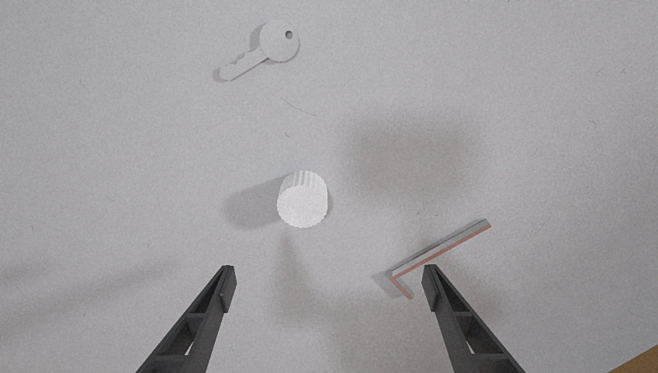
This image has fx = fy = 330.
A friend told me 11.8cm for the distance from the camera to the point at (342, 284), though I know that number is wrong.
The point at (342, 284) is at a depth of 25.8cm.
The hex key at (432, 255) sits 23.6cm from the camera.
